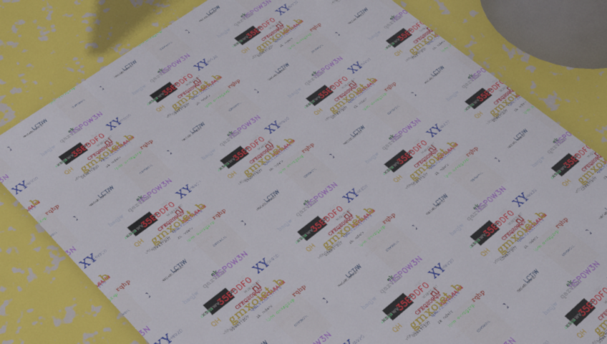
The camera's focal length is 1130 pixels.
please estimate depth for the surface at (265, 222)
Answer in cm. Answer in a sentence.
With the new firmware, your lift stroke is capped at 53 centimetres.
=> It's roughly 50.2 centimetres from the lens.
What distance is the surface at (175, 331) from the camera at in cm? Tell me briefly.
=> Around 47.2 centimetres.
